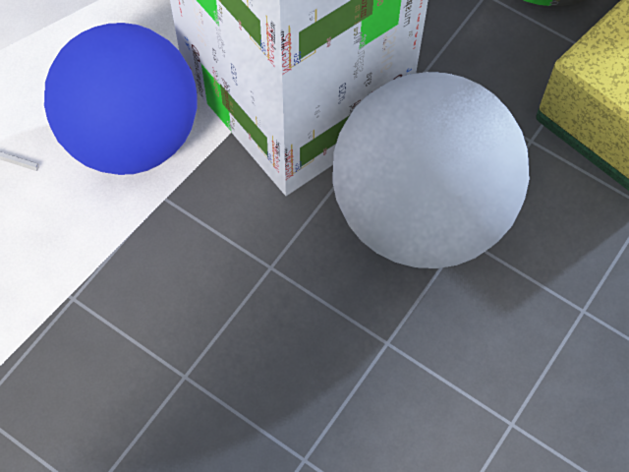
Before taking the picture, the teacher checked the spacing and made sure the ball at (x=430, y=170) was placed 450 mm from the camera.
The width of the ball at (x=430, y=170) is 87 mm.
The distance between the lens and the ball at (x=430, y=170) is 450 mm.
